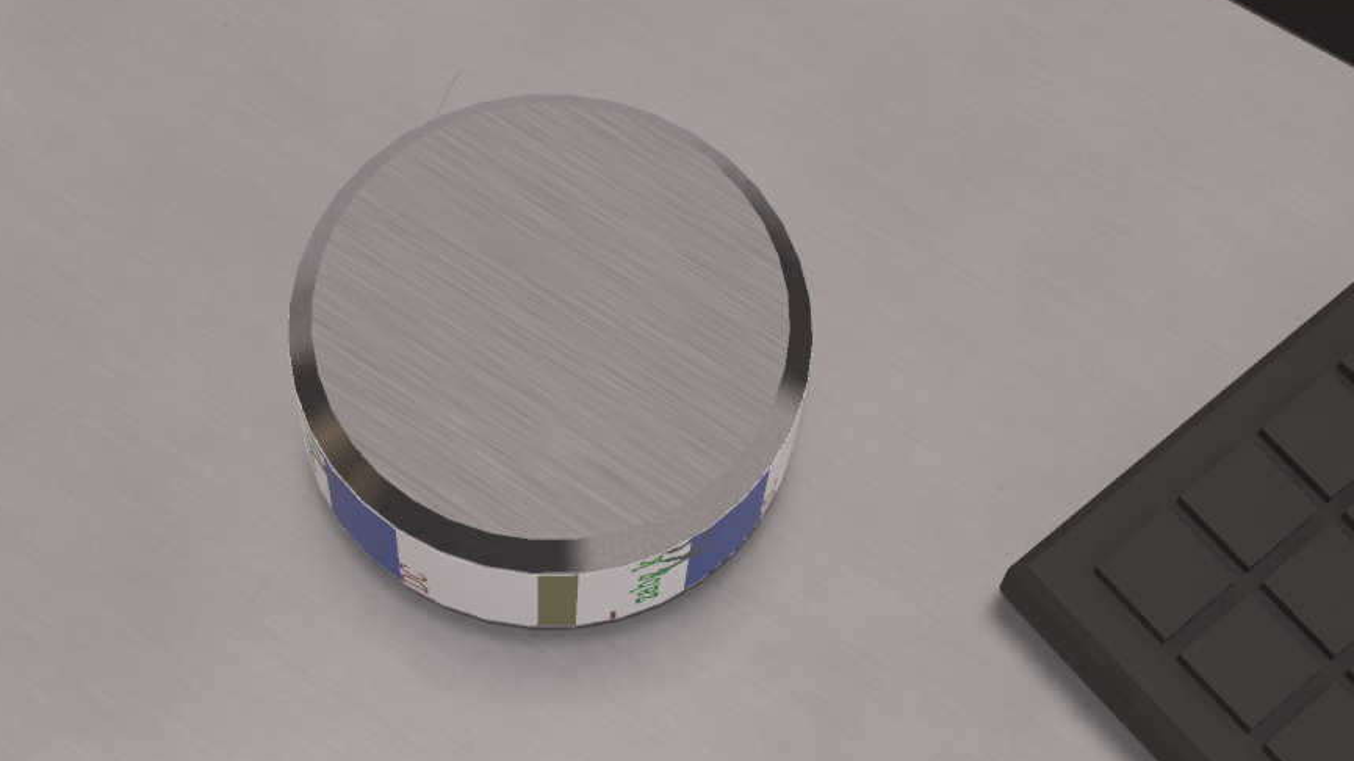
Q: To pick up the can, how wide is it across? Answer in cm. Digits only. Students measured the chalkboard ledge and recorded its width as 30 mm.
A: 8.3
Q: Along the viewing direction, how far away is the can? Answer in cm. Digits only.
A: 45.5
